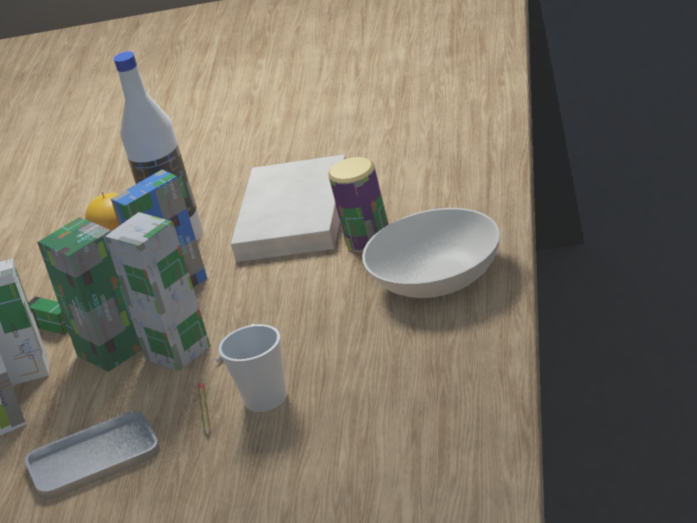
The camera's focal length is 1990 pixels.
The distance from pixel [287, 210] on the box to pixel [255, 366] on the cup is 0.5 m.
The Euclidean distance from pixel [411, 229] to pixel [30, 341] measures 0.5 m.
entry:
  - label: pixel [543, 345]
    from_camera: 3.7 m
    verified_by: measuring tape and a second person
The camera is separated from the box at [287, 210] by 2.9 m.
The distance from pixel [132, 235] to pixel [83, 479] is 0.3 m.
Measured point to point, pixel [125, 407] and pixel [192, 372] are 0.1 m apart.
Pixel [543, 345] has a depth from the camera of 3.7 m.
